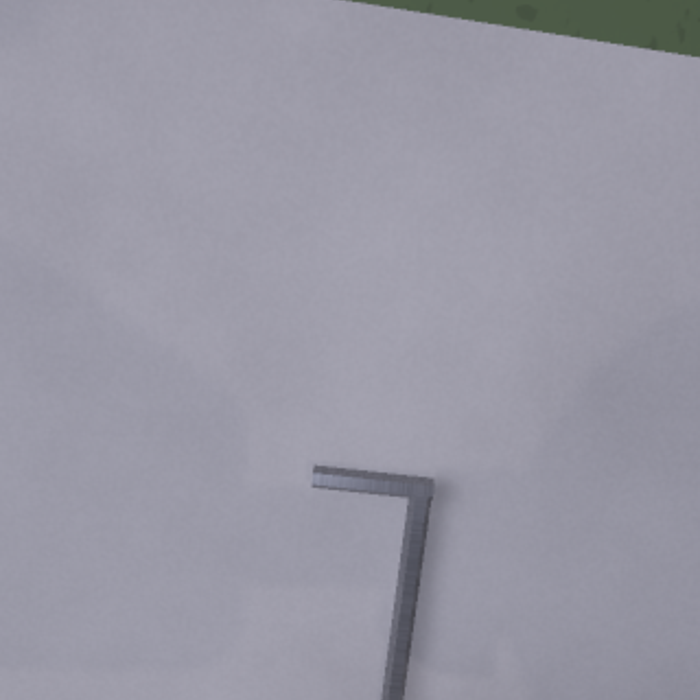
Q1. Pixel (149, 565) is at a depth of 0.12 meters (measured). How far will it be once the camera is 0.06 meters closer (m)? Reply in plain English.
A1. That comes to 0.06 meters.

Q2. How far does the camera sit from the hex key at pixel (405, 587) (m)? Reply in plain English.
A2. It's 0.118 meters away.

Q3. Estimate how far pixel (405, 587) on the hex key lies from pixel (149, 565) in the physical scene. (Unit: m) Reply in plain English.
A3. I get 0.033 meters.

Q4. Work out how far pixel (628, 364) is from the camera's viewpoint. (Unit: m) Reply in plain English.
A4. That's 0.118 meters.

